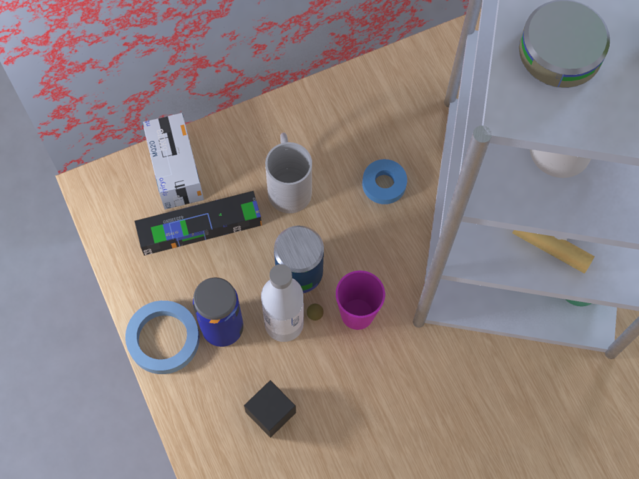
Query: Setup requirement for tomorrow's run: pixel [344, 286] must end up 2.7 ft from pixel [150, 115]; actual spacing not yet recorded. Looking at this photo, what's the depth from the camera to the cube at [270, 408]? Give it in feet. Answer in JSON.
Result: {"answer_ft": 5.2}
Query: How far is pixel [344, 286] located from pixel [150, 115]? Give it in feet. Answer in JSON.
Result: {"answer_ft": 2.3}
